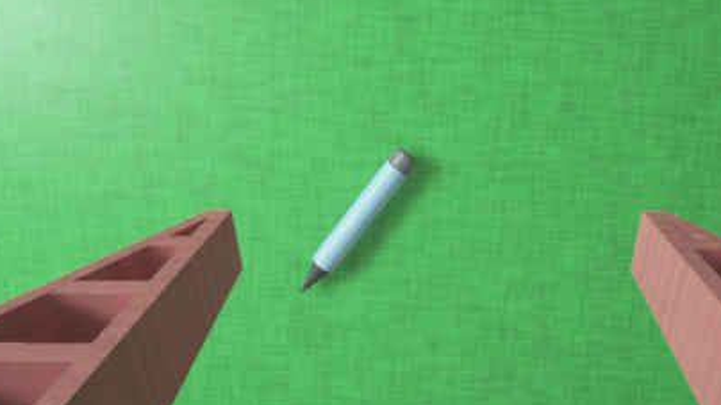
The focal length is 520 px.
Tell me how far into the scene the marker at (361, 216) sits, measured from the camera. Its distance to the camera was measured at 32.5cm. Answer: 32.5cm
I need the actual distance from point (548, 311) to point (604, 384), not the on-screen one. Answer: about 7cm
